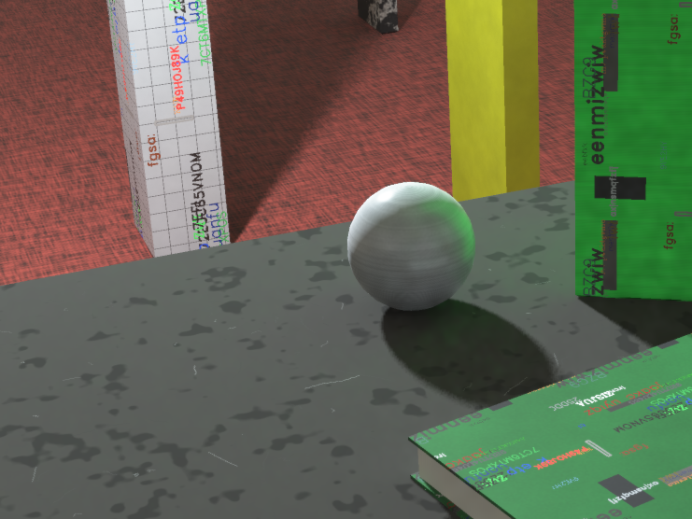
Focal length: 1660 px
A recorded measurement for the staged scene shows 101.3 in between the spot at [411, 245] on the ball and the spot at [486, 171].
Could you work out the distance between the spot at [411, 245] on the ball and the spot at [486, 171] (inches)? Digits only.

101.3

